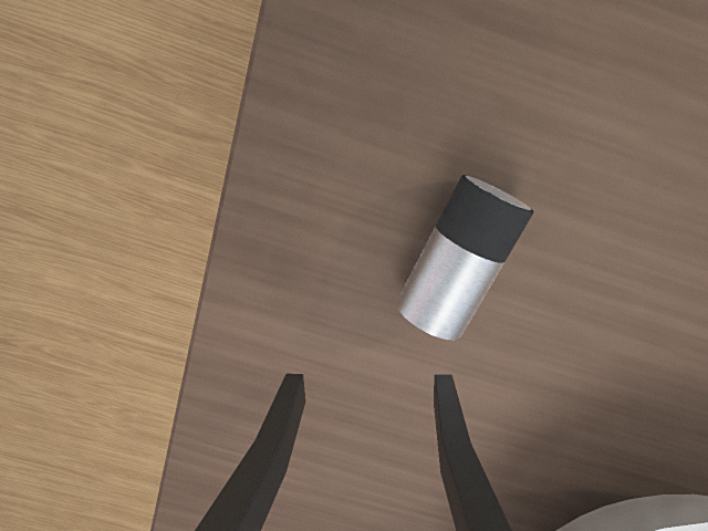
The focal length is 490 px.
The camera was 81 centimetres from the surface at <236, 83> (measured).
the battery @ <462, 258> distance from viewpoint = 15.4 centimetres
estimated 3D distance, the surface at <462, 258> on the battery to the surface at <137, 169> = 84.3 centimetres
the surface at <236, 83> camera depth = 81 centimetres
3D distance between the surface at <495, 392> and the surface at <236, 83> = 74.4 centimetres
